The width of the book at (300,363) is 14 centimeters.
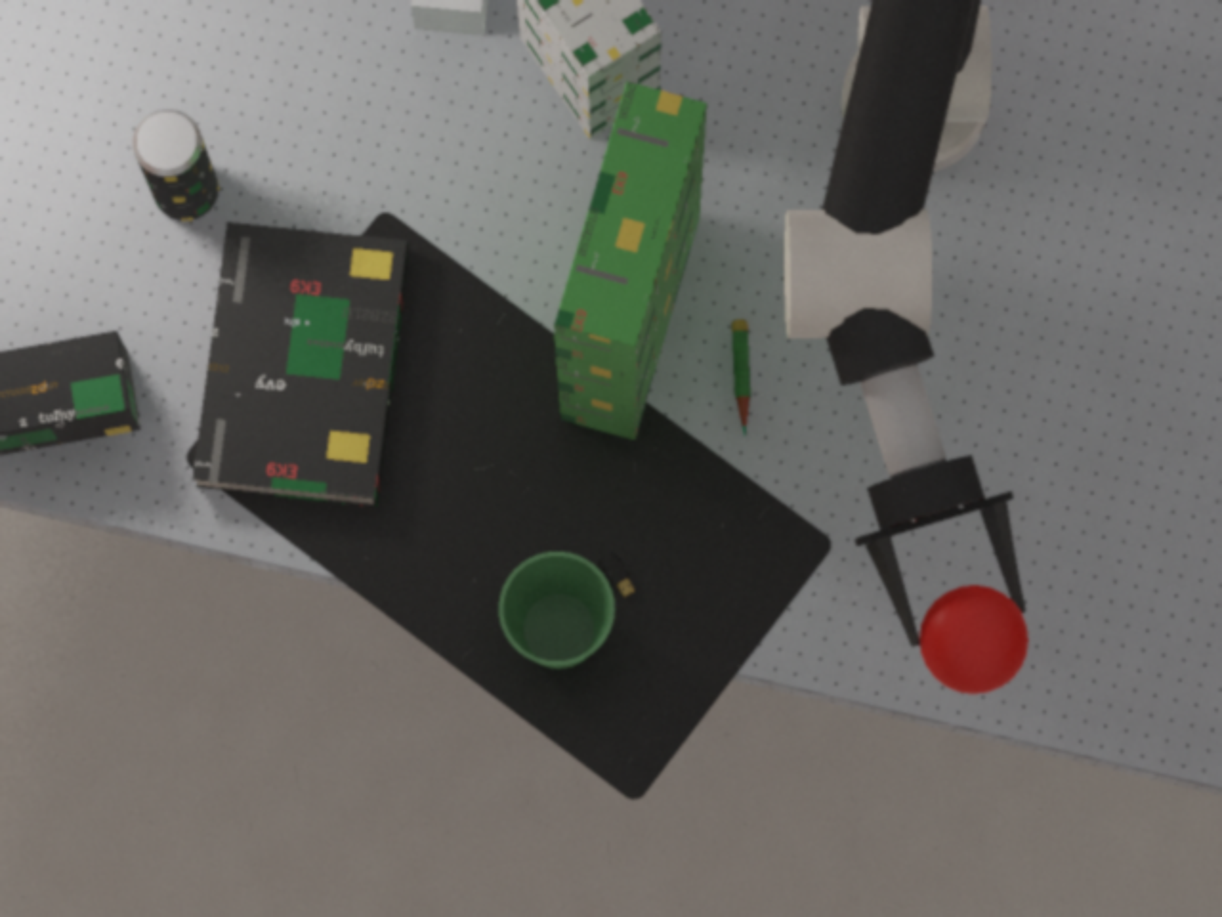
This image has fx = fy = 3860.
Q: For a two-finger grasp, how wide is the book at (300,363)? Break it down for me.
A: True size = 14.0 cm (as stated)
Answer: 14.0 cm
